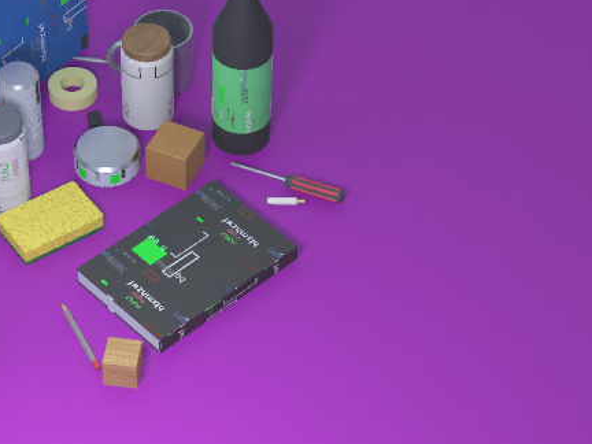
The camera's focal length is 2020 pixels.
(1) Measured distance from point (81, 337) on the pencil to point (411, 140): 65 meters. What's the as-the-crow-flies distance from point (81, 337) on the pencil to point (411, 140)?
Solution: It looks closer to 0.54 meters, so I'd double-check that 65 meters.
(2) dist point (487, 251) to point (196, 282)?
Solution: 0.37 meters
